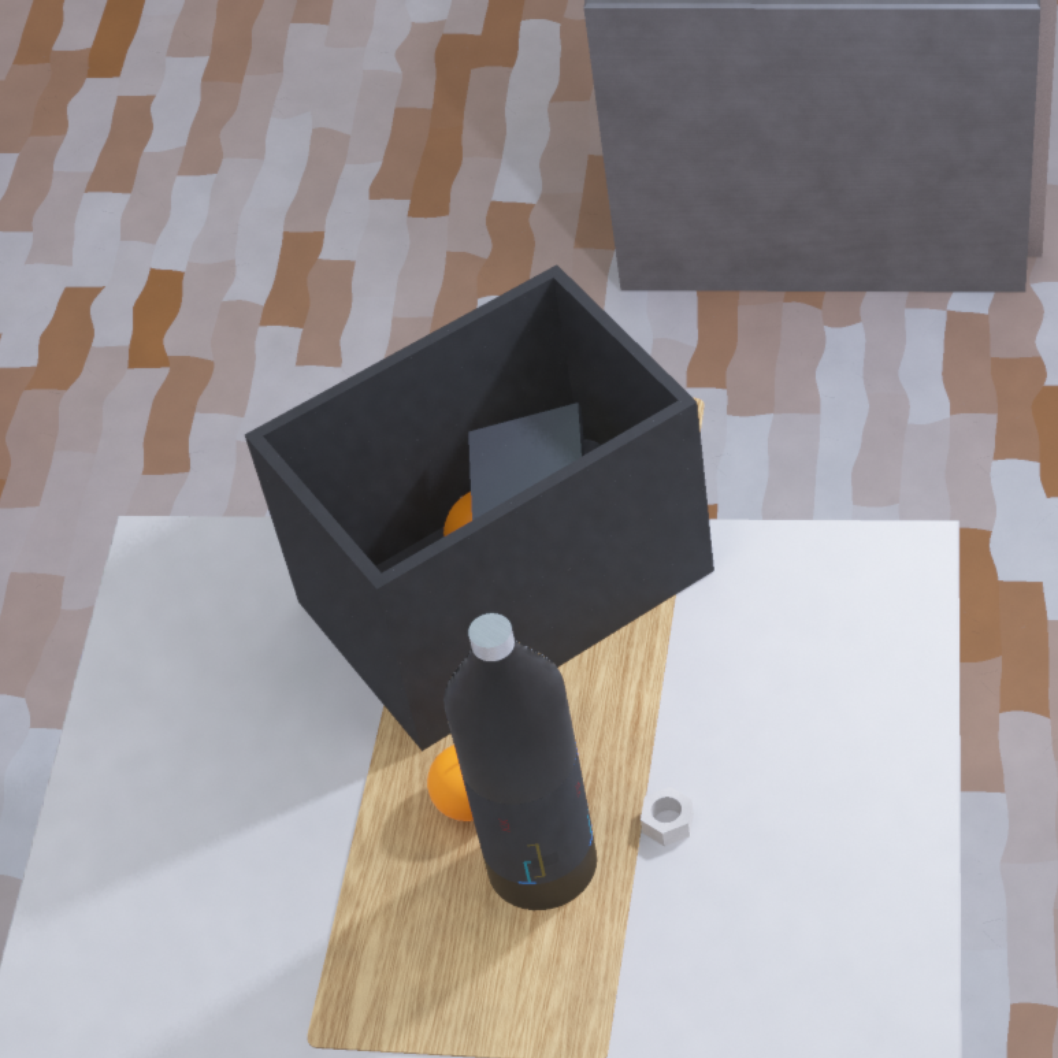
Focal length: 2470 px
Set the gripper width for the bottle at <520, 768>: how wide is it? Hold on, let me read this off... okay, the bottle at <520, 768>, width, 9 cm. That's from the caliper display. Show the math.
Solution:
Real size: about 9.0 cm (given)
No estimate is needed, so the answer is 9.0 cm.
